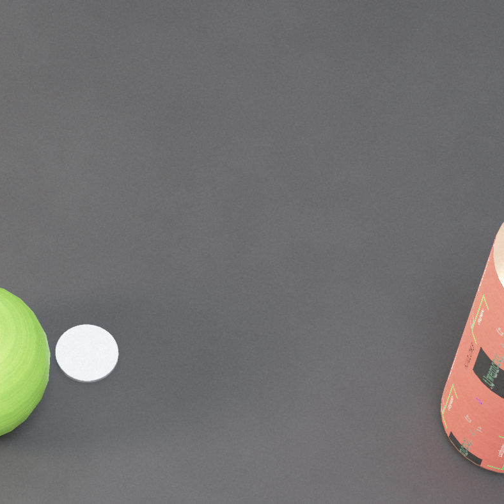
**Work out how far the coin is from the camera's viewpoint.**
about 100.7 cm

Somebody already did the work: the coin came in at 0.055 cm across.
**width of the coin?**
That 0.055 cm doesn't fit this picture. I'd estimate 2.5 cm.

